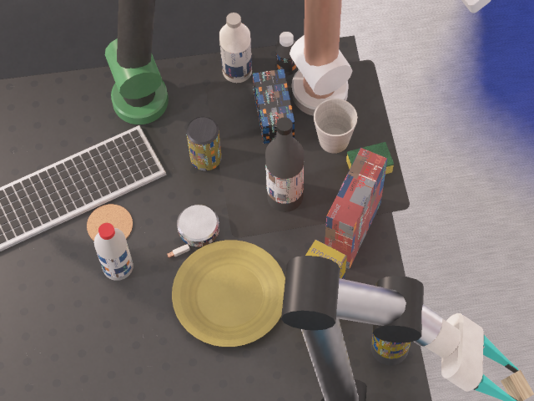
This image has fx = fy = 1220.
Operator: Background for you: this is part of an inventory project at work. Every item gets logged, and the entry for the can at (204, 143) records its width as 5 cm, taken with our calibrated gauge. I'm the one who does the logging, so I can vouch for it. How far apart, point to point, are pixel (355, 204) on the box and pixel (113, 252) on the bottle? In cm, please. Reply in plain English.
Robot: I get 38 cm.
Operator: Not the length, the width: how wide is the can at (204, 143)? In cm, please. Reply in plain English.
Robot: No need to estimate: it's 5 cm.
